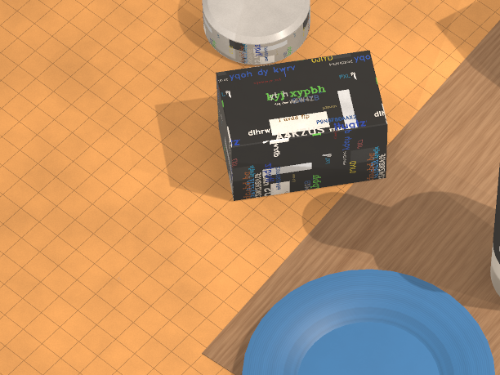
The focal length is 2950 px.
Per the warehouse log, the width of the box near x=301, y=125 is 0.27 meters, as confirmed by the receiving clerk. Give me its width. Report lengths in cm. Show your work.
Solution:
Actual span ~ 27.0 cm (from the question)
No estimate is needed, so the answer is 27.0 cm.
